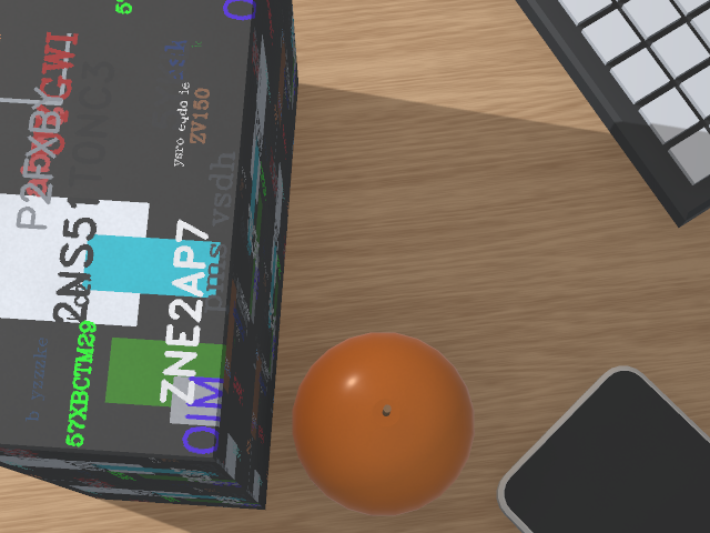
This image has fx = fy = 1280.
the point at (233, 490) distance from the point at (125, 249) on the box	10.6 cm
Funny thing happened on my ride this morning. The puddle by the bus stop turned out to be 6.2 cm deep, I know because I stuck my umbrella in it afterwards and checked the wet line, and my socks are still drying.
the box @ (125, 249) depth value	28.2 cm
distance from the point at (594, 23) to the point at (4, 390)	29.8 cm
